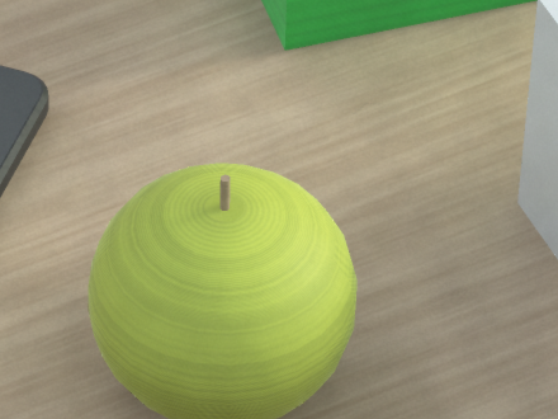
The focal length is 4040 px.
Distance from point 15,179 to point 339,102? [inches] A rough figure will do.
4 inches
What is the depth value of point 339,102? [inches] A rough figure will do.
45 inches
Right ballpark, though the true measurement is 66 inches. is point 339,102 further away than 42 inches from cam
Yes
